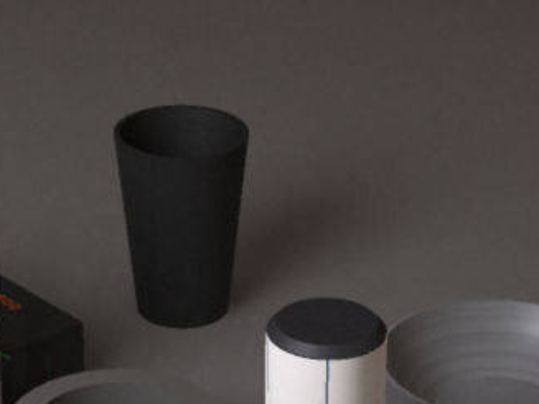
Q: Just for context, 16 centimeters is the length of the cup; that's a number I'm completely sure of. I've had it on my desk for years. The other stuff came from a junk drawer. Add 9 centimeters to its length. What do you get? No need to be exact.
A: 25 centimeters.
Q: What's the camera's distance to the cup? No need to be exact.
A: Approximately 167 centimeters.
